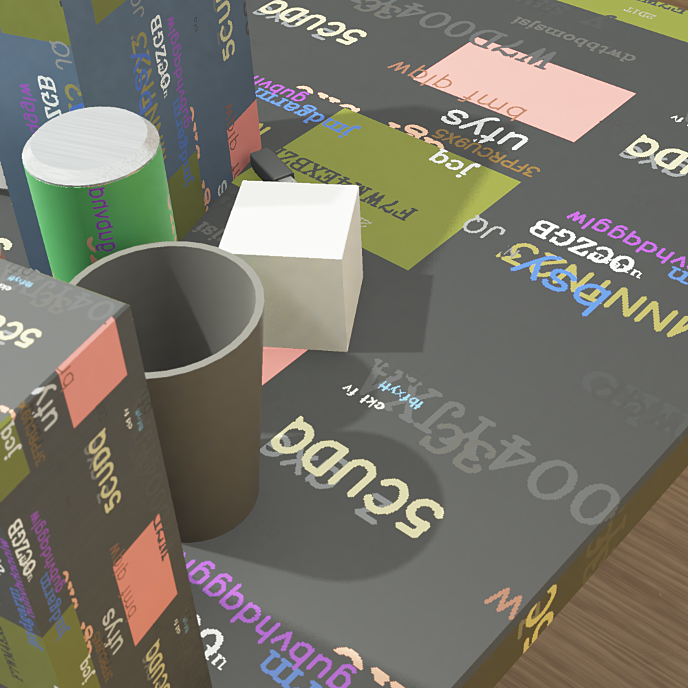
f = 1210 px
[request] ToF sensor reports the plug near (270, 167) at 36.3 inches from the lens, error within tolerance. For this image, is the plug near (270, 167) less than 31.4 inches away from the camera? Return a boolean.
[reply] False
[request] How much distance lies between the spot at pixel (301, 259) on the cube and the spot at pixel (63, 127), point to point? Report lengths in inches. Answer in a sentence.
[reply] Measured point to point, the spot at pixel (301, 259) on the cube and the spot at pixel (63, 127) are 6.5 inches apart.
